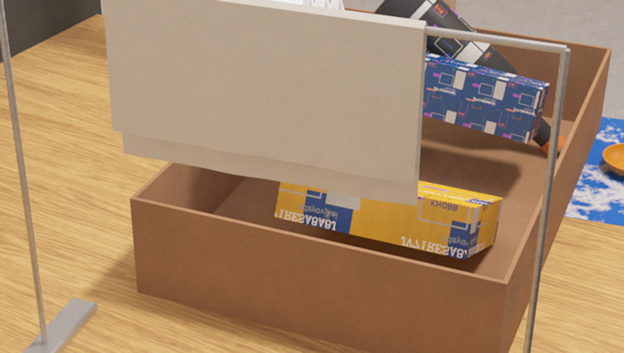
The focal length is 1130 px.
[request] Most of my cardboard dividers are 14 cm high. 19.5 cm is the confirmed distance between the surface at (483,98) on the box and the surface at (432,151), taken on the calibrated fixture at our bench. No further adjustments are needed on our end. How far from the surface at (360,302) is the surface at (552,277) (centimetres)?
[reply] 31.4 cm.
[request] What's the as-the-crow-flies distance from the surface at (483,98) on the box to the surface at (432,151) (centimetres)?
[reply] 19.5 cm.
